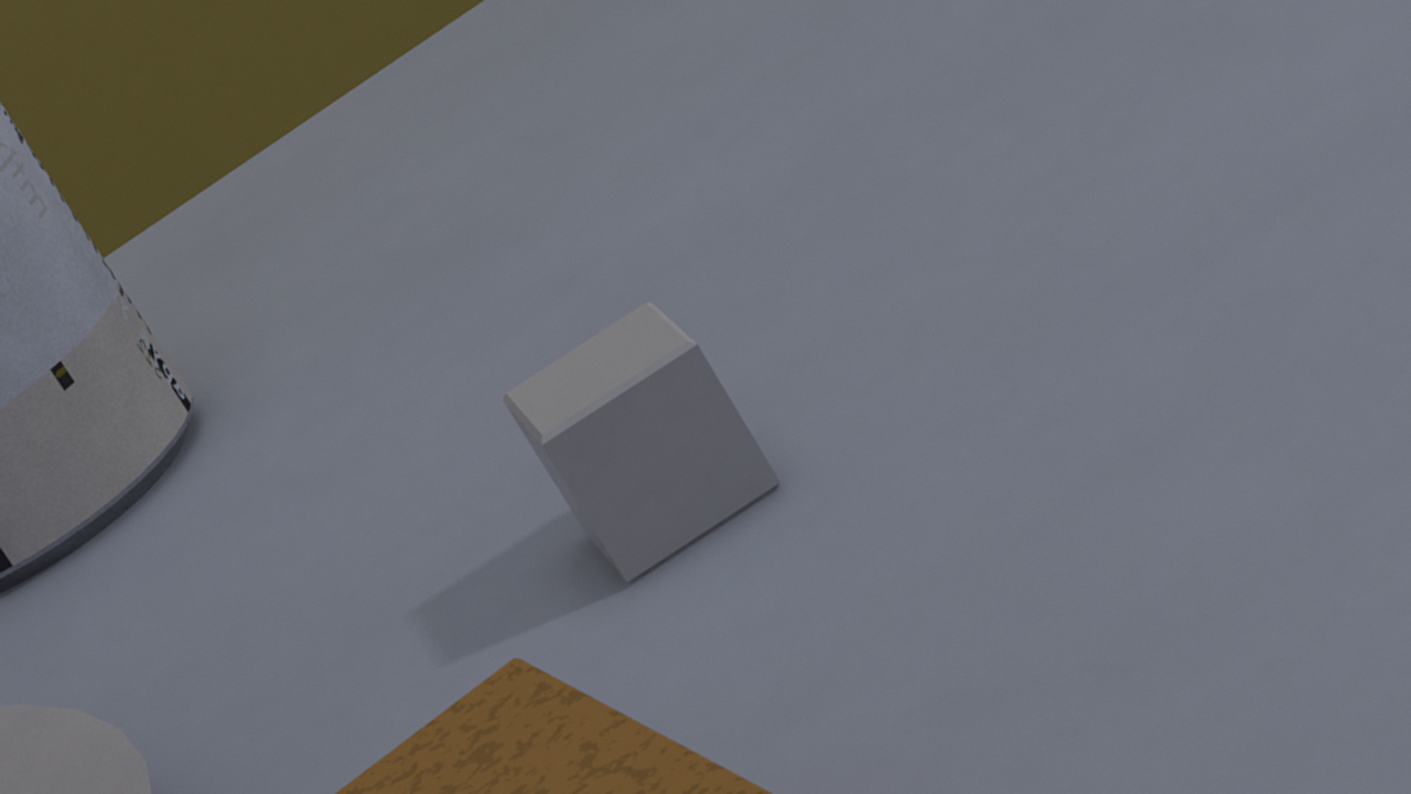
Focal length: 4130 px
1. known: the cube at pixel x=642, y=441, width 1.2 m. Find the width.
I think there's been a mix-up: it looks like 1.2 inches, not 1.2 m.
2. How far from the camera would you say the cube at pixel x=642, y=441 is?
Approximately 24.7 inches.
